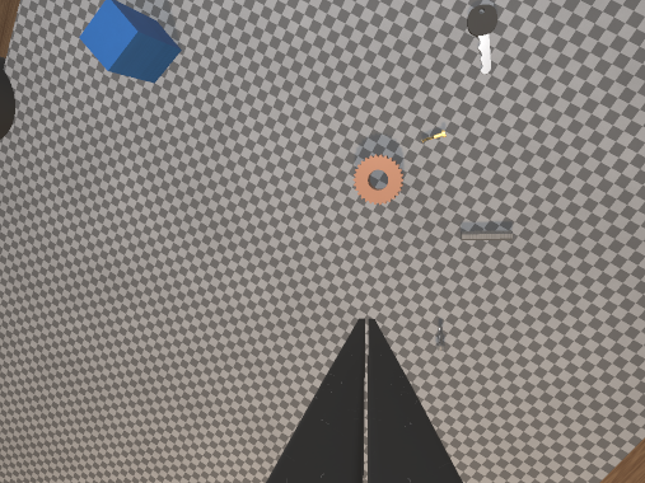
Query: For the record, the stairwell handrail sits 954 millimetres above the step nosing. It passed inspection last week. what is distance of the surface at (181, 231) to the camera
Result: 366 millimetres
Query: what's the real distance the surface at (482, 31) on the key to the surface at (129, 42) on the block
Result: 263 millimetres
